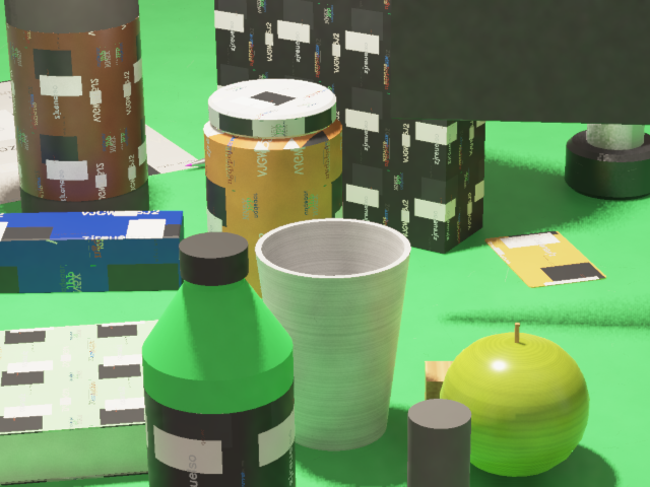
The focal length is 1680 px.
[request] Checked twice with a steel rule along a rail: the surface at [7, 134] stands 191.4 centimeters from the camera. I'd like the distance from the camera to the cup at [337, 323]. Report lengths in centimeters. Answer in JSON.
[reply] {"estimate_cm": 117.8}
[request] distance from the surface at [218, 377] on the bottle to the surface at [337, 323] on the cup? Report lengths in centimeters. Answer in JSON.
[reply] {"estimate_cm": 19.7}
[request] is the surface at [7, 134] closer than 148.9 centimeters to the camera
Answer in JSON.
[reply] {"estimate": false}
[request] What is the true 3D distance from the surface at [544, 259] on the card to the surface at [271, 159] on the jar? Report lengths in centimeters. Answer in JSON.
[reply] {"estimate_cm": 30}
